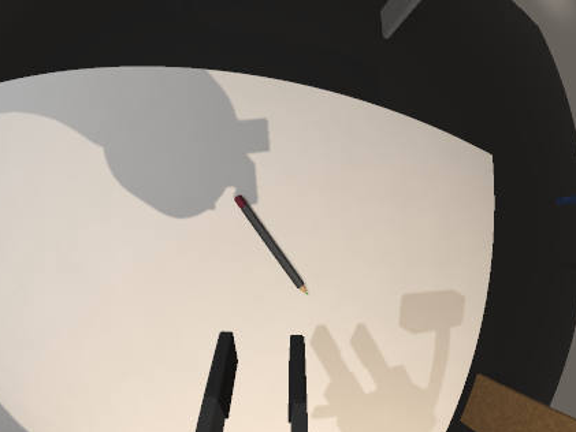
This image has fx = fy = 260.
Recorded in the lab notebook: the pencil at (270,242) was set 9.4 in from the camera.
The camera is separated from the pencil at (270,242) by 9.4 in.
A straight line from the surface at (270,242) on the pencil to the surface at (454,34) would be 101.3 in long.
